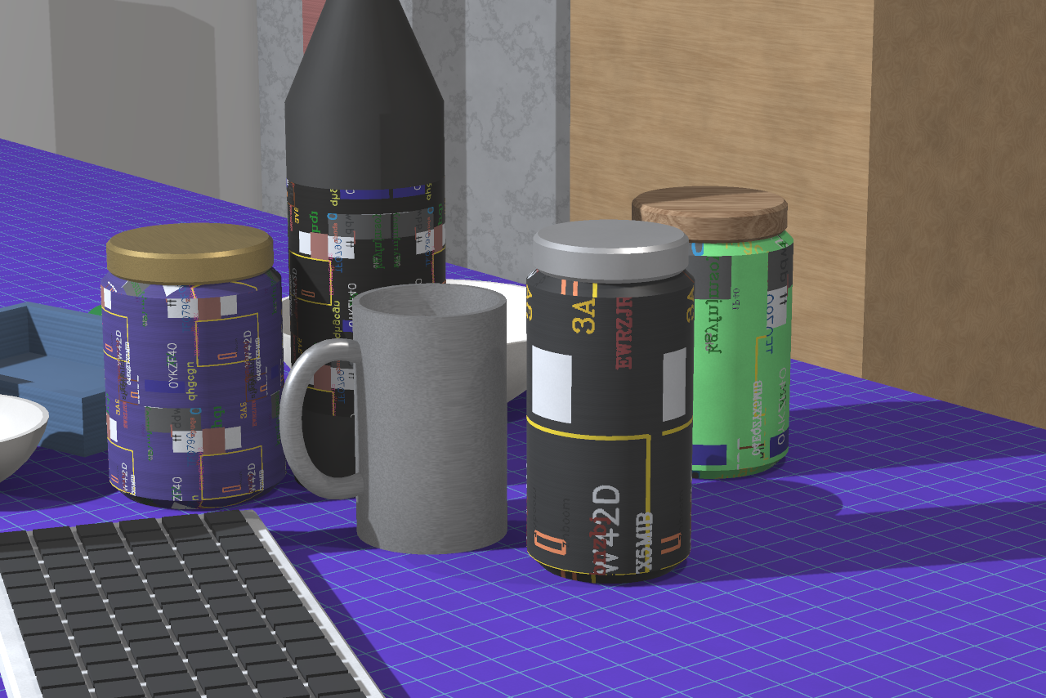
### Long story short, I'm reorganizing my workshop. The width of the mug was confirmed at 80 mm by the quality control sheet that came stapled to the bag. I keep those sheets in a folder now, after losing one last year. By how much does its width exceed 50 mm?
30 mm

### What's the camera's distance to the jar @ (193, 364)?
896 mm

